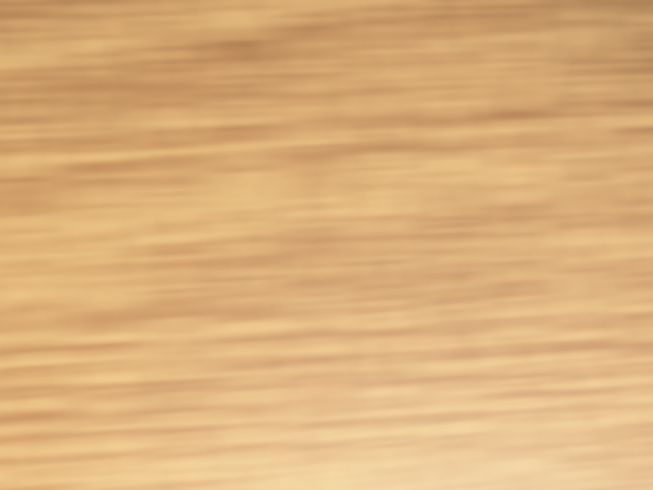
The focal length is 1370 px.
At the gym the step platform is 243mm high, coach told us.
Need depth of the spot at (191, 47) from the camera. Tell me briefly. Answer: 150mm.
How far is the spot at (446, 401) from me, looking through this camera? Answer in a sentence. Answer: I'd say 161mm.
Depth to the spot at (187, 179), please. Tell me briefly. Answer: Somewhere near 153mm.
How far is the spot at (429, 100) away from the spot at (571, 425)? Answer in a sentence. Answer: It's about 43mm.
